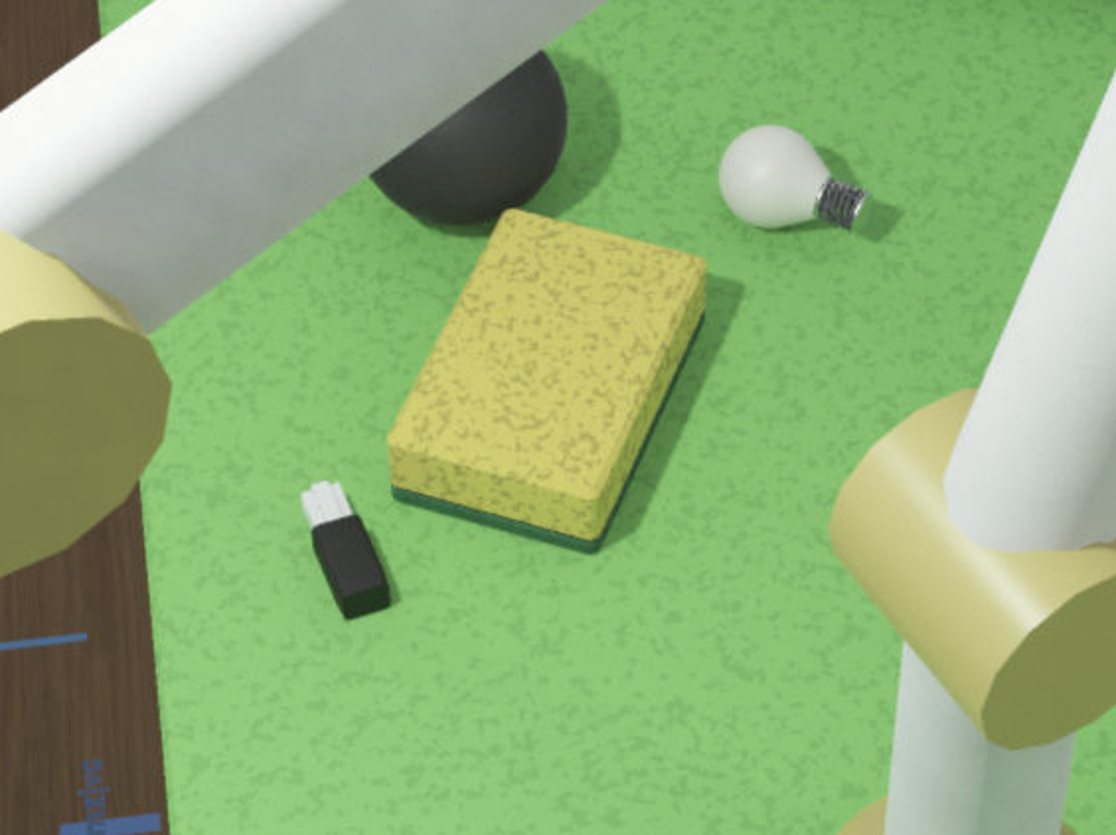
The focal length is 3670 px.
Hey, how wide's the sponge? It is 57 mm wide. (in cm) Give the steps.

True size: about 5.7 cm (your figure)
So the width is 5.7 cm.
